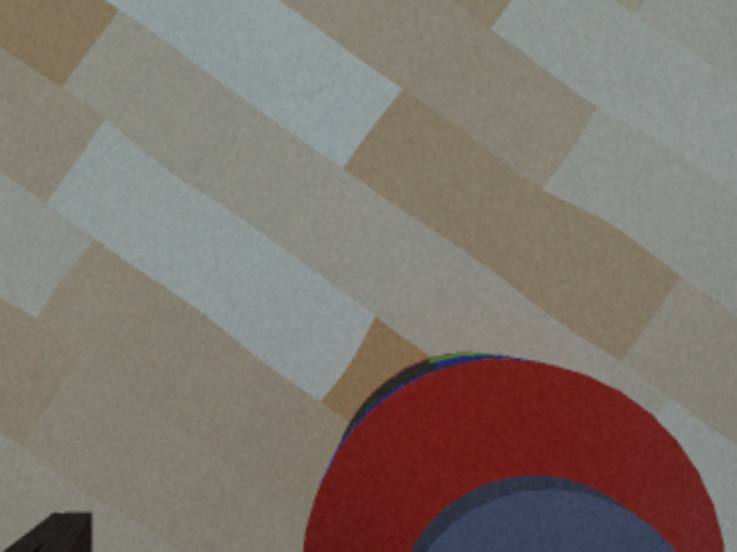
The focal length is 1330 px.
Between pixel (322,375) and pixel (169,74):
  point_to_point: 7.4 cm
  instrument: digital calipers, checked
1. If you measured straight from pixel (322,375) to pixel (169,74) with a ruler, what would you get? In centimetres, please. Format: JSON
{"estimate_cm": 7.4}
